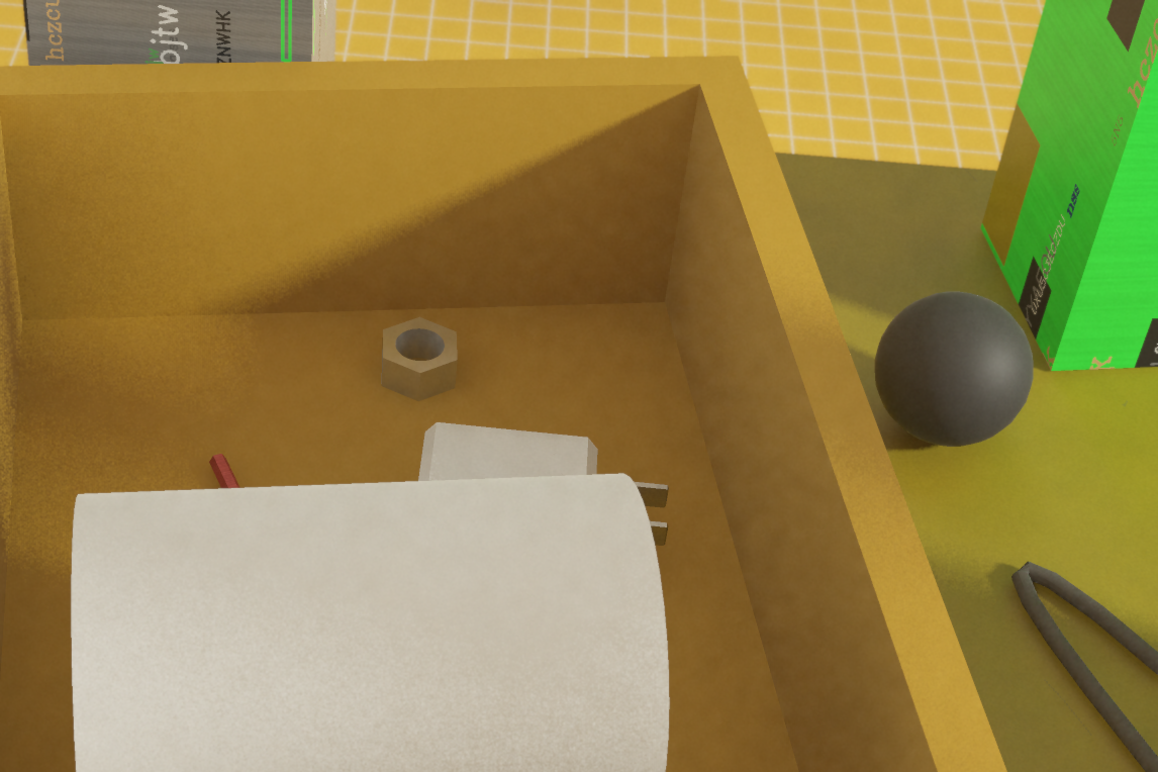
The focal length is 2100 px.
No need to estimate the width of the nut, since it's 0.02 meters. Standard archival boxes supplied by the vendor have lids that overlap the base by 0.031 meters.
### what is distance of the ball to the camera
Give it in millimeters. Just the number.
541

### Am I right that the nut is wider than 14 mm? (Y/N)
Y

